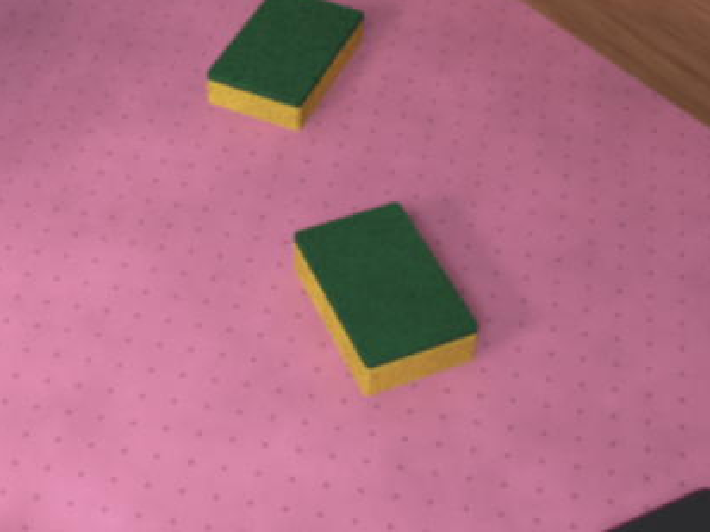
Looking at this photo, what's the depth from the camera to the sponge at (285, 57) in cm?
85.3 cm
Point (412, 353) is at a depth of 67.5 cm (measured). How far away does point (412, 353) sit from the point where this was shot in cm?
67.5 cm
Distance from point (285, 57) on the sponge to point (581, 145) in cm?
18.8 cm
